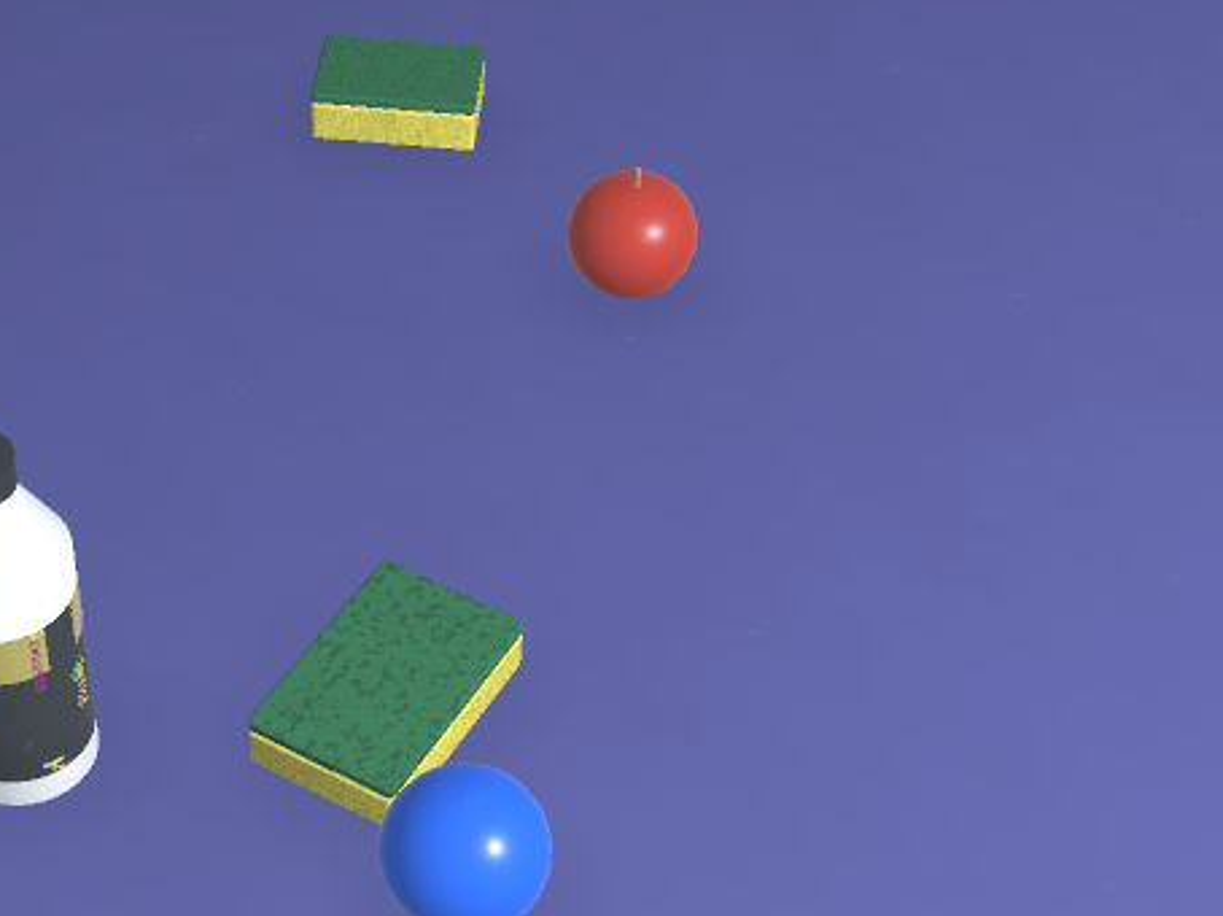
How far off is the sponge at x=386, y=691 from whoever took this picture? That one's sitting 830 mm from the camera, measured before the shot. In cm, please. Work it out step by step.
Depth ≈ 83.0 cm (given)
So the depth is 83.0 cm.
